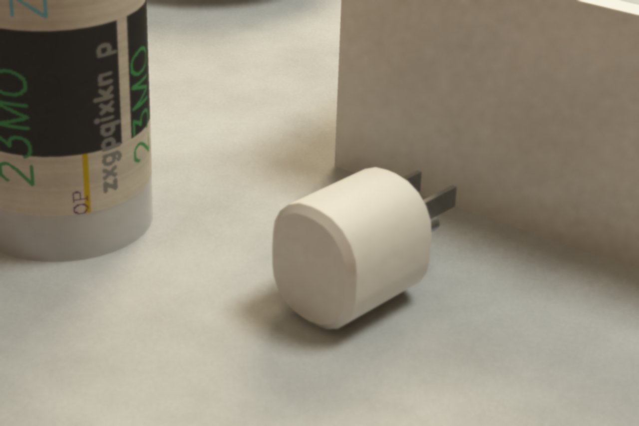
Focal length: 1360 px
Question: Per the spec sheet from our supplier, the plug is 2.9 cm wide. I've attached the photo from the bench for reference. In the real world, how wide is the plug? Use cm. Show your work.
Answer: Physical span ≈ 2.9 cm, as given
No estimate is needed, so the answer is 2.9 cm.
